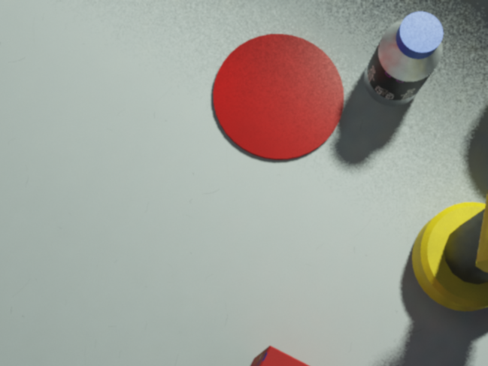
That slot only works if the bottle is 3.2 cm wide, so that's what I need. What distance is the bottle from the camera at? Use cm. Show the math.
Actual size ≈ 4.3 cm
Opposite edges: (379, 41), (429, 75)
Size in pixels = √((429 - 379)² + (75 - 41)²) = 60 px
Focal length ≈ 980 px
Depth = focal length × actual size / size in pixels = 980 × 4.3 / 60 = 70.2 cm
